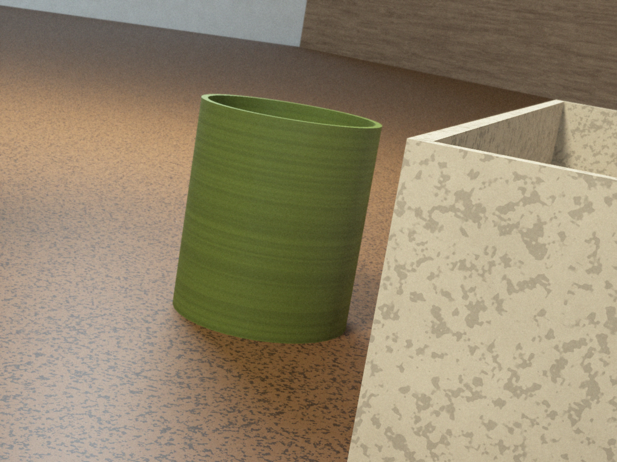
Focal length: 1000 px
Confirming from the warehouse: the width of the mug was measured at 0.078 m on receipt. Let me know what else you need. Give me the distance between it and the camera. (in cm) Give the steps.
Actual size = 7.8 cm (given)
Opposite edges: (185, 207), (362, 235)
Apparent size = √((362 - 185)² + (235 - 207)²) = 179 px
Depth = focal length × actual size / apparent size = 1000 × 7.8 / 179 = 43.6 cm
